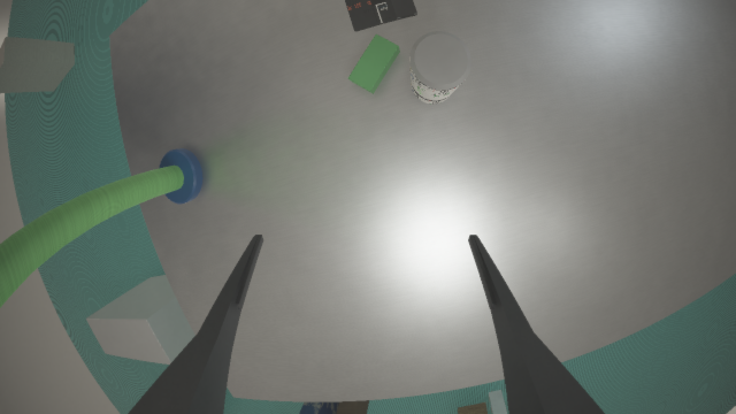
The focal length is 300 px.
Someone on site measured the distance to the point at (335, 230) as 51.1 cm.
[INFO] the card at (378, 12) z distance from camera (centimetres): 41.3
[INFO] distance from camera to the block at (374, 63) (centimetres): 40.4
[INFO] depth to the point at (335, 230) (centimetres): 51.1
